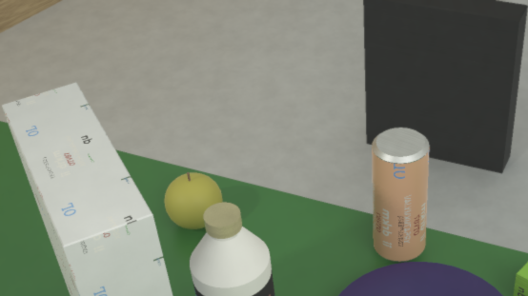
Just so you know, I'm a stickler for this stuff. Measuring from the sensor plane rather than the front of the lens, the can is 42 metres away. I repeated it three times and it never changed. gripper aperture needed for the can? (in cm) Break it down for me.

42 metres can't be right, so I'll go by the picture.
Distance ≈ 83.0 cm
Endpoints: (373, 194), (427, 194)
Size in pixels = 427 - 373 = 54 px
Focal length ≈ 870 px
Real size = distance * size in pixels / focal length = 83.0 * 54 / 870 = 5.2 cm
